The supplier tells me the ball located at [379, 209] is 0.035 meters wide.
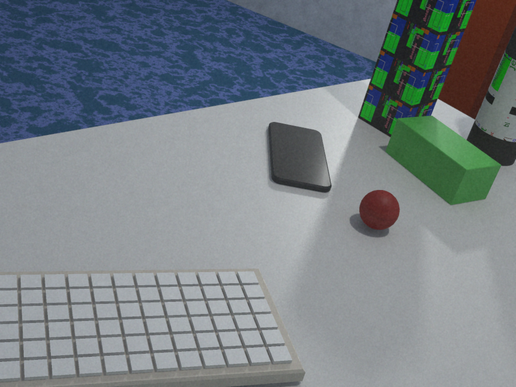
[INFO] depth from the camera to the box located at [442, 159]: 0.722 meters
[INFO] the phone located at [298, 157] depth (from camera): 0.718 meters
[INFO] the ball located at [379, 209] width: 0.035 meters
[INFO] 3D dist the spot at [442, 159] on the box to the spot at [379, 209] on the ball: 0.134 meters
